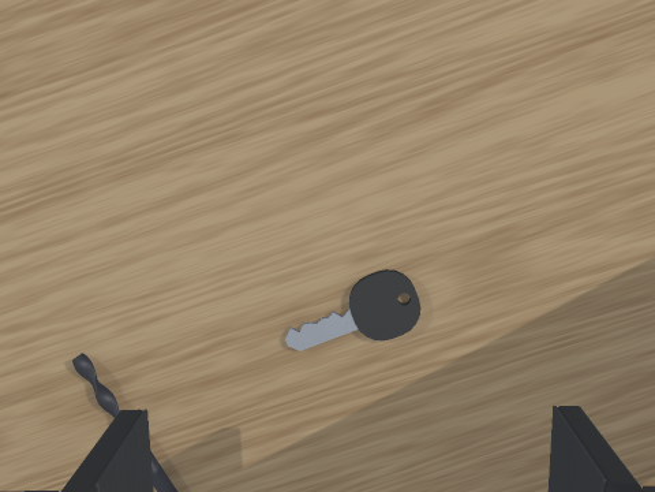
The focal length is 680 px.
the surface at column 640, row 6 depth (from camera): 19.7 cm
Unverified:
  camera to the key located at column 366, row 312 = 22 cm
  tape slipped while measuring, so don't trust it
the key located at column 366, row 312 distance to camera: 21.4 cm
